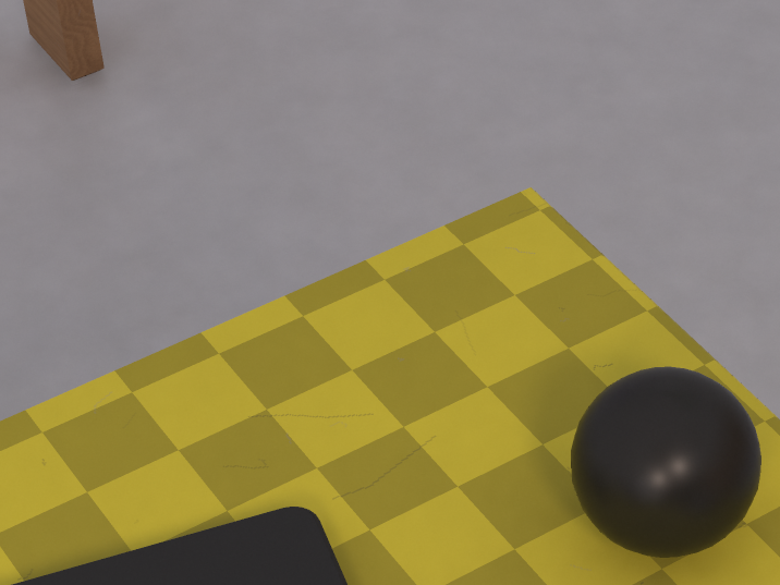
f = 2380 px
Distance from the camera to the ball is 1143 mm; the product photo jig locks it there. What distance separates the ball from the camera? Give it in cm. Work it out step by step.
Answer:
Depth ≈ 114.3 cm, as given
So the depth is 114.3 cm.
